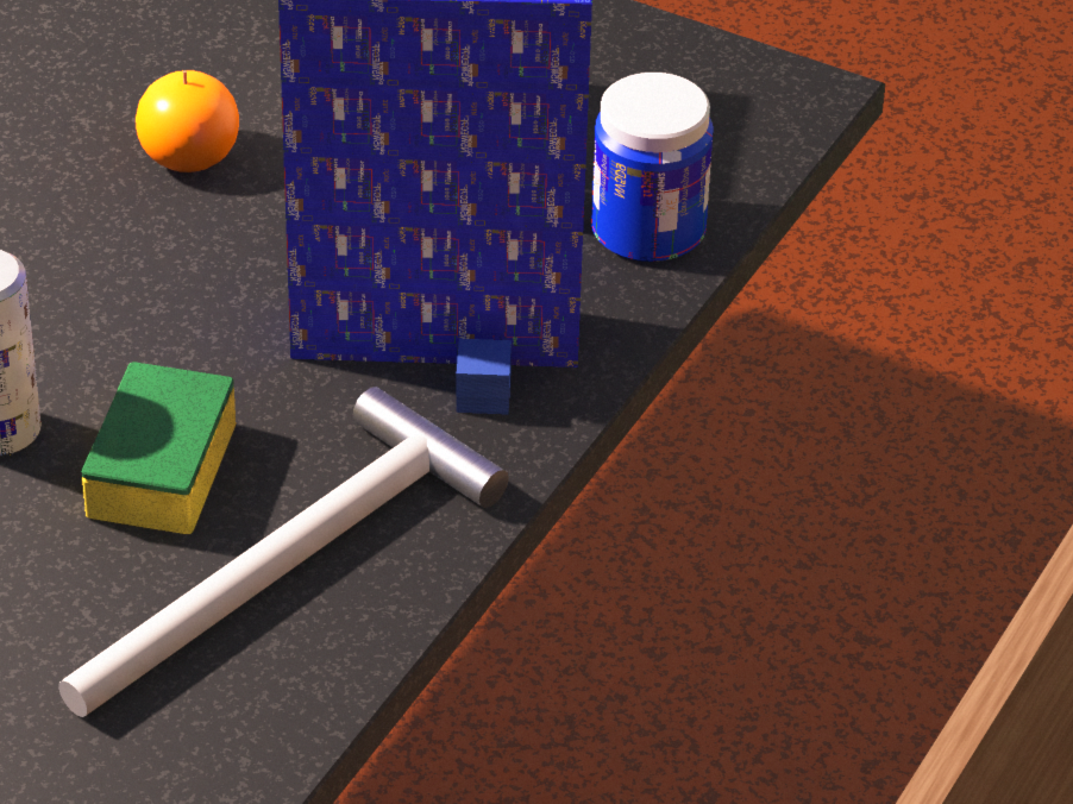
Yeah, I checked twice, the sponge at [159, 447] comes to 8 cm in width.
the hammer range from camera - 217 cm
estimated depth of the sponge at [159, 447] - 221 cm
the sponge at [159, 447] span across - 8 cm
